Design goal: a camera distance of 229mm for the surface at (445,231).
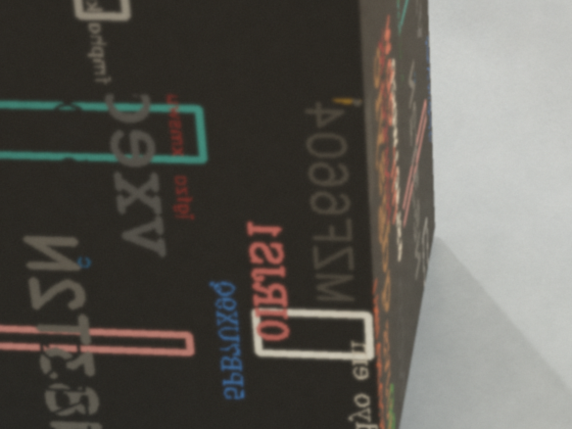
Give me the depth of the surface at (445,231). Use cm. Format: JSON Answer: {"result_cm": 31}
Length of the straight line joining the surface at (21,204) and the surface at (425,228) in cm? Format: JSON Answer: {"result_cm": 7.3}
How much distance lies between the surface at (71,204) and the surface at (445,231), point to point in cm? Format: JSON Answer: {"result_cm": 8.4}
